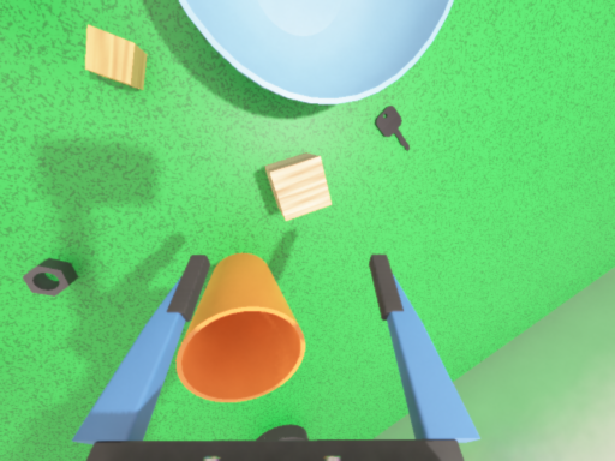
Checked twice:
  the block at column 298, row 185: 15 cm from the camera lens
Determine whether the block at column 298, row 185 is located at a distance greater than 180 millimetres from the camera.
no
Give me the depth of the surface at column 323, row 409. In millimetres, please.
about 290 millimetres
